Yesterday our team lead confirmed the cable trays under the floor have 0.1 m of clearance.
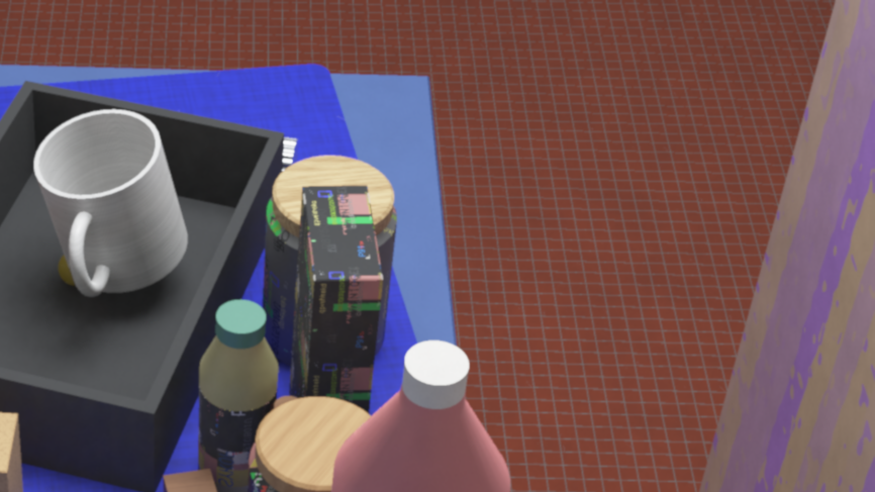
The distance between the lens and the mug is 1.33 m.
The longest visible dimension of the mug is 0.13 m.
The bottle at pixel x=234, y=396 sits 1.22 m from the camera.
